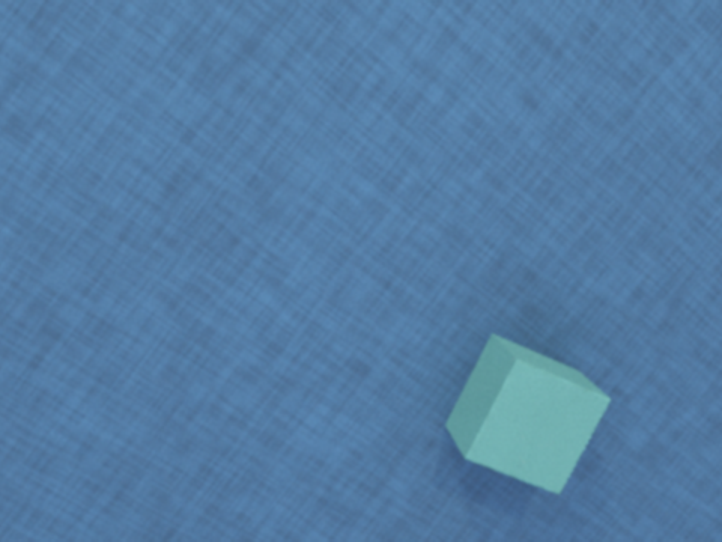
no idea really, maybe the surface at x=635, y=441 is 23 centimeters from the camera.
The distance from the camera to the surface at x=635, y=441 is 29.6 centimeters.
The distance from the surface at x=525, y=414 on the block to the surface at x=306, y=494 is 8.3 centimeters.
